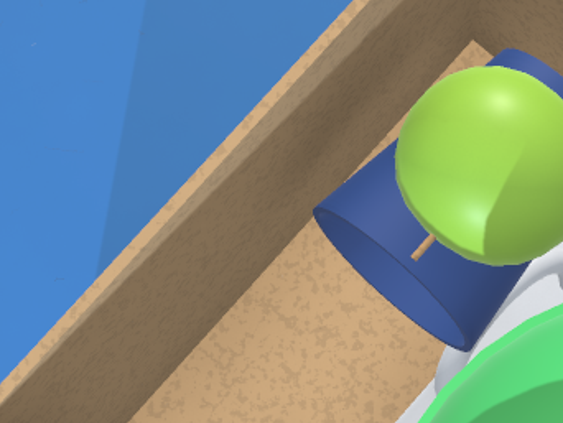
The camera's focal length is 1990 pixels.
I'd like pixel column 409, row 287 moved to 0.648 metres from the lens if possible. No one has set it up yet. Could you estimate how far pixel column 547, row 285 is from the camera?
Its depth is about 0.77 metres.

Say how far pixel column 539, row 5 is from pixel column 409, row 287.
It comes to 0.117 metres.

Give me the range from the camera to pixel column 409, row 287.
About 0.747 metres from the camera.

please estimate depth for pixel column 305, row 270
The depth is 0.832 metres.

